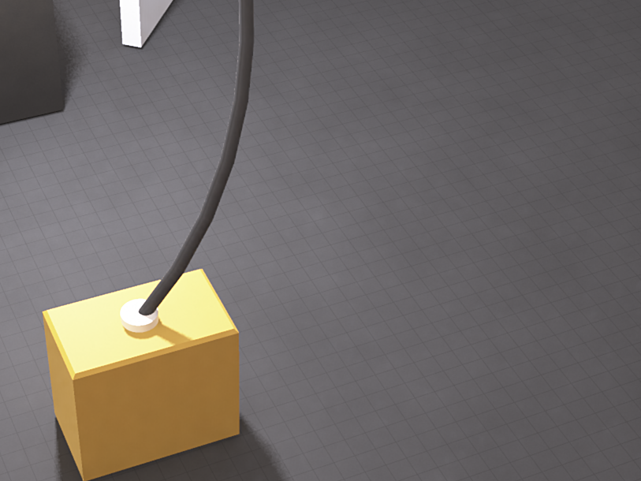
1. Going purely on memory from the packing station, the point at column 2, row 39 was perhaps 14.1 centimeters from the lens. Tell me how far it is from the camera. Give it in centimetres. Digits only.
95.6
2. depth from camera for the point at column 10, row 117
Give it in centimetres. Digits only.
99.5
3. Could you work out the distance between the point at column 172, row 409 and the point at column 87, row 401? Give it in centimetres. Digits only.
4.9
